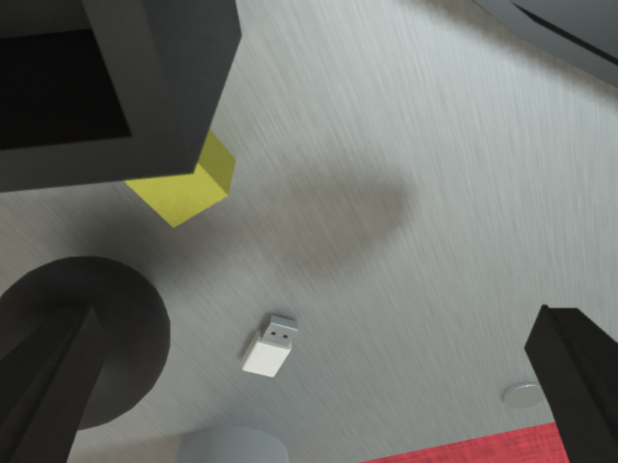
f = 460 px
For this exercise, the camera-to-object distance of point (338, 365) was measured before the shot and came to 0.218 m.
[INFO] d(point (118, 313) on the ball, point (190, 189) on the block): 0.046 m
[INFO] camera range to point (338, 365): 0.218 m
